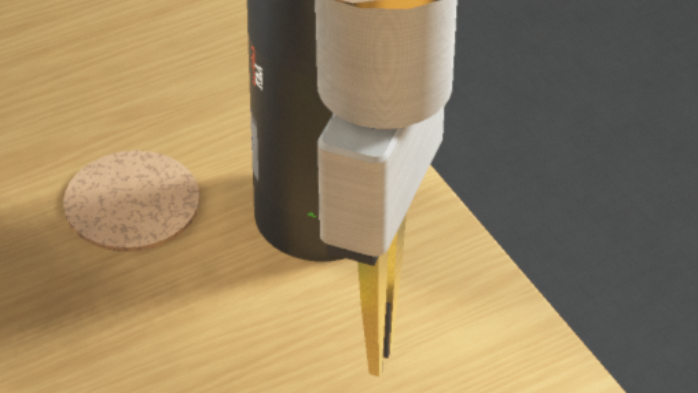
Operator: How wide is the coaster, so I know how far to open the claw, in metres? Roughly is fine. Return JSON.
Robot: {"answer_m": 0.09}
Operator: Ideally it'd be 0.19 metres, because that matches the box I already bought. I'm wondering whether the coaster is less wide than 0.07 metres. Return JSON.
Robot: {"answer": false}
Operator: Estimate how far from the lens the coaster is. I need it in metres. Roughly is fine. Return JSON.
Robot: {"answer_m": 1}
